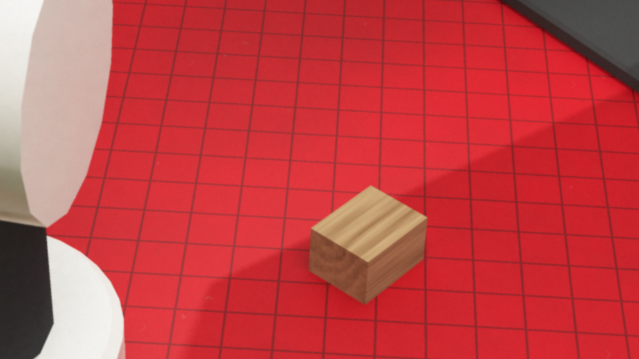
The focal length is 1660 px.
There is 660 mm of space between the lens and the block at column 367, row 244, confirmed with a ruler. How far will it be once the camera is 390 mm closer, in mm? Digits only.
270

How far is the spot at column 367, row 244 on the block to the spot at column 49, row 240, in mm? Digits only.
124

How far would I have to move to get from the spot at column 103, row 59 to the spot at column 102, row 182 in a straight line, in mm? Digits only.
171

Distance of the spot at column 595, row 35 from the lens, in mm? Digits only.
807

